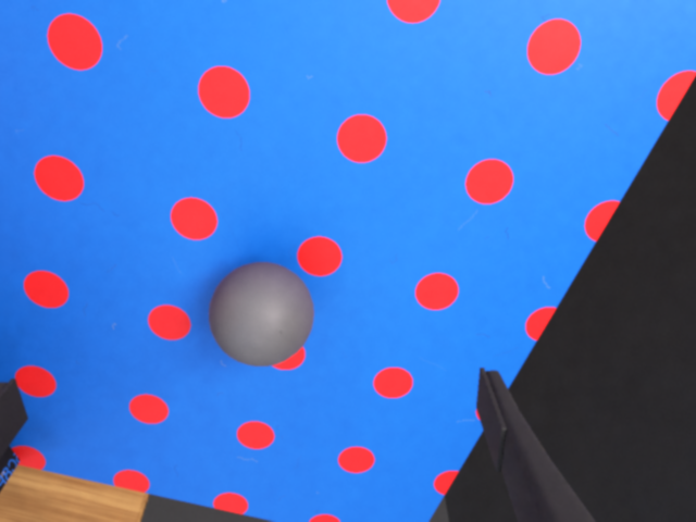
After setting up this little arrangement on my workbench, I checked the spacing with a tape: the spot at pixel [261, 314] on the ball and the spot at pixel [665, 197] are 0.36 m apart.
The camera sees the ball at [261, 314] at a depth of 0.157 m.
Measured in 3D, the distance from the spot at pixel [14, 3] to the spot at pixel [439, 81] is 0.108 m.
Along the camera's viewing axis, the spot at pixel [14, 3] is 0.147 m out.
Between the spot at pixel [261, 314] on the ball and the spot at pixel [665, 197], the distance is 0.36 m.
